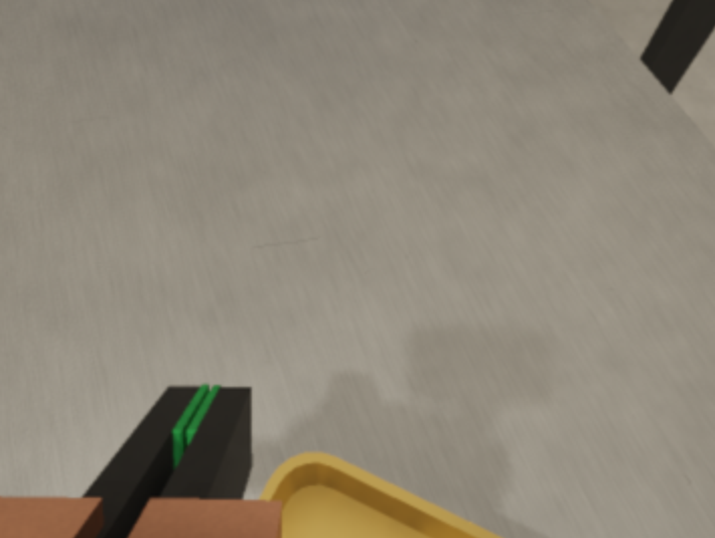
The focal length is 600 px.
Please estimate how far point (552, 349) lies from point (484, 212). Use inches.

About 3.9 in.

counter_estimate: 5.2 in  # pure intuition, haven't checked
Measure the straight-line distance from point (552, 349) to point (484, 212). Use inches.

About 3.9 in.

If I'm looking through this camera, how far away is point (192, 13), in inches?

About 18.6 in.

